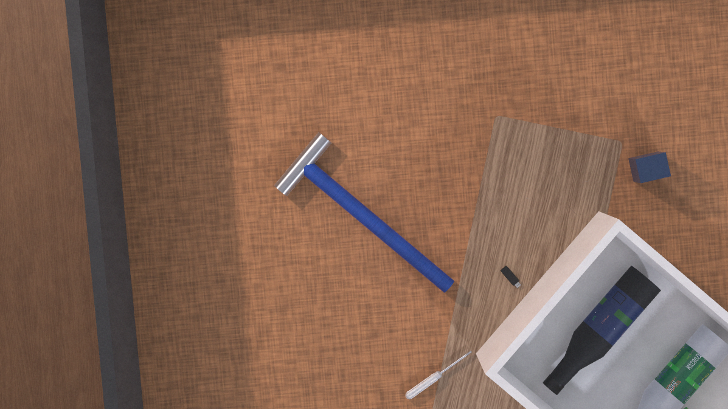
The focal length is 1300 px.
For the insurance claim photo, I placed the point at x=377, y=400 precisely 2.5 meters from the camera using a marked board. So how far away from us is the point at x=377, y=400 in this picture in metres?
2.5 meters
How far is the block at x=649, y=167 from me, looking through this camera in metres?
approximately 2.4 meters
